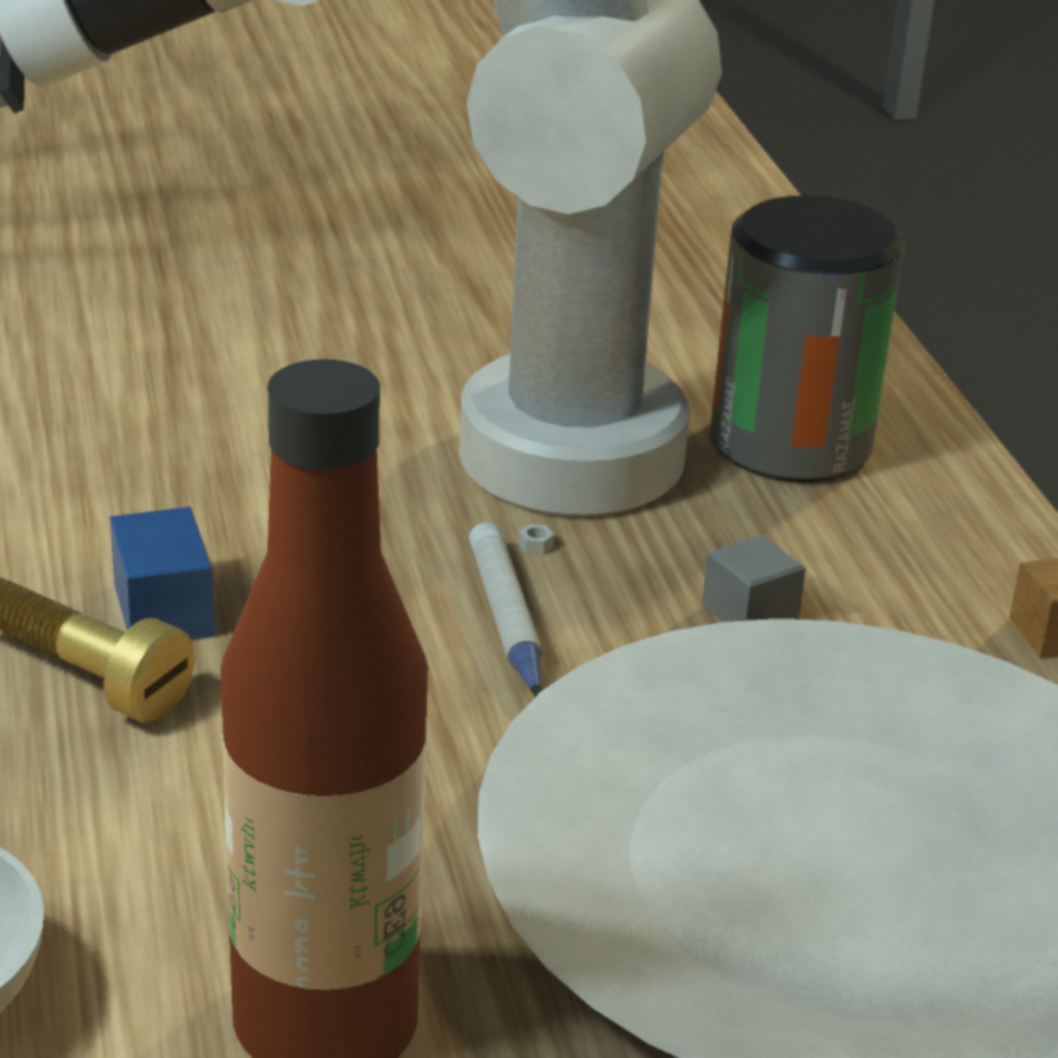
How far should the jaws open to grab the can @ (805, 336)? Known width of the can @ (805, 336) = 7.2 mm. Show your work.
7.2 mm can't be right, so I'll go by the picture.
Depth ≈ 97.1 cm
Edge pixels: (721, 329), (888, 348)
Apparent size = sqrt((888 - 721)^2 + (348 - 329)^2) = 168 px
Focal length ≈ 2220 px
Actual size = depth * apparent size / focal length = 97.1 * 168 / 2220 = 7.3 cm
